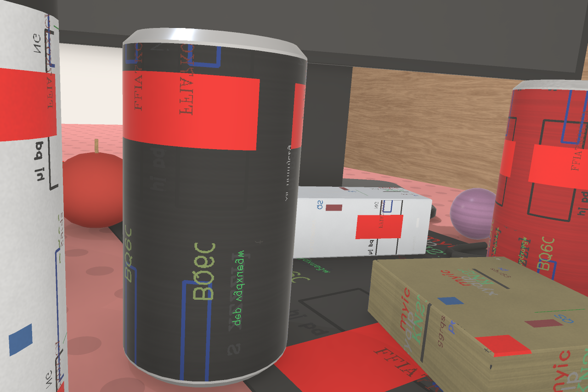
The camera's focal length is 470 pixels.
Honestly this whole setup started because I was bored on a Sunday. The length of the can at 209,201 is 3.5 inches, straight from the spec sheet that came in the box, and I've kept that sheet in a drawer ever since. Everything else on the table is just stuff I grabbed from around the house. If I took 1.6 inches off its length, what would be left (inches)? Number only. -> 1.9
